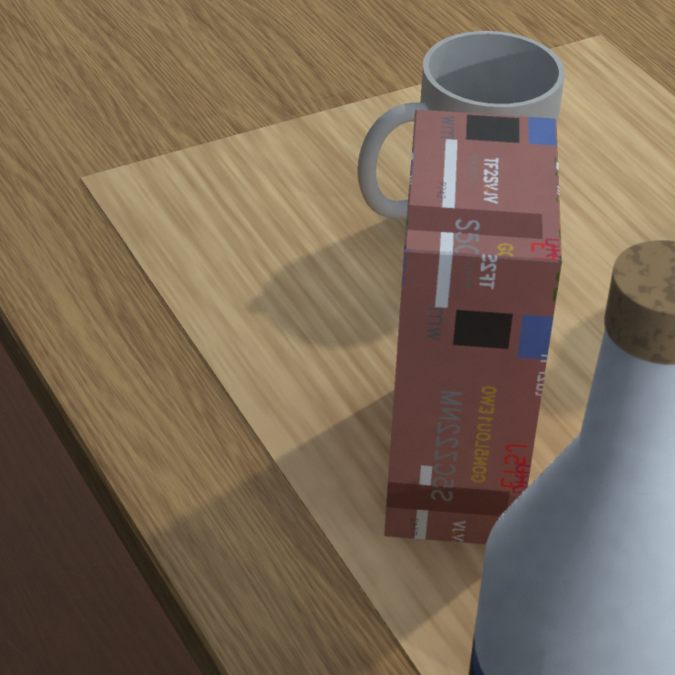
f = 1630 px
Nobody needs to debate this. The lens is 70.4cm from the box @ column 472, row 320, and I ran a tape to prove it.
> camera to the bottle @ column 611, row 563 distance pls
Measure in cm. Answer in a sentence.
The camera is 48.8cm from the bottle @ column 611, row 563.
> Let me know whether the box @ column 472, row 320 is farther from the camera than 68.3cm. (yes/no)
yes
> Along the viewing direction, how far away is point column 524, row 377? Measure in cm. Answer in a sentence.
The depth is 72.4cm.
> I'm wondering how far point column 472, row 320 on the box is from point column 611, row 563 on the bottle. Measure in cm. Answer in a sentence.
It comes to 23cm.
